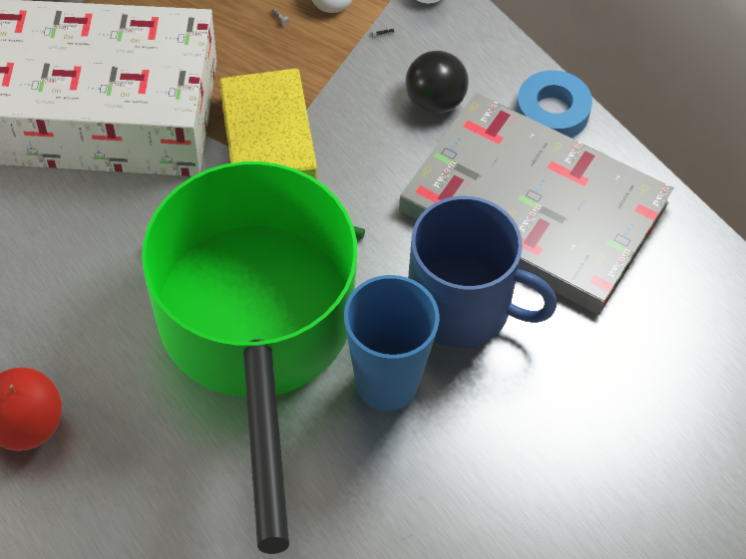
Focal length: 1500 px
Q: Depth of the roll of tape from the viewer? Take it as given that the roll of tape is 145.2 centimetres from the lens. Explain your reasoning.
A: Distance from the camera ≈ 145.2 cm (your figure)
So the depth is 145.2 cm.
